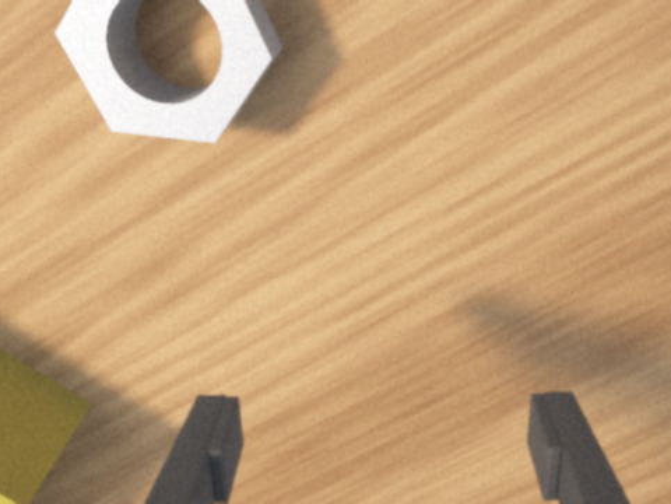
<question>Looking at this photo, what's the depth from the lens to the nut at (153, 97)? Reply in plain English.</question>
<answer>The nut at (153, 97) has a depth from the camera of 162 mm.</answer>
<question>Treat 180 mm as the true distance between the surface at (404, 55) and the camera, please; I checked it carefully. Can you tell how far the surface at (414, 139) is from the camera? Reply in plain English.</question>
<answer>The range from the camera to the surface at (414, 139) is 188 mm.</answer>
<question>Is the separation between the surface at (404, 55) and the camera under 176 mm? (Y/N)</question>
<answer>N.</answer>
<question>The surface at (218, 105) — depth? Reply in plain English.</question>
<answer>In camera coordinates, the surface at (218, 105) has a depth of 166 mm.</answer>
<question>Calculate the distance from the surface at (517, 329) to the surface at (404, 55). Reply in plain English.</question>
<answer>Going straight from the surface at (517, 329) to the surface at (404, 55) covers 83 mm.</answer>
